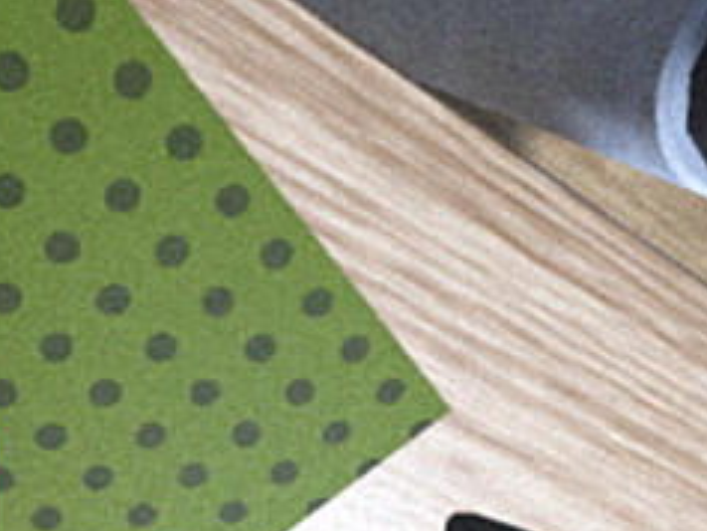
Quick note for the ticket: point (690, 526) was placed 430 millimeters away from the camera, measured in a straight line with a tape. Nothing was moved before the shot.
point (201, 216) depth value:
274 millimeters
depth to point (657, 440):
398 millimeters
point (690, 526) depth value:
430 millimeters
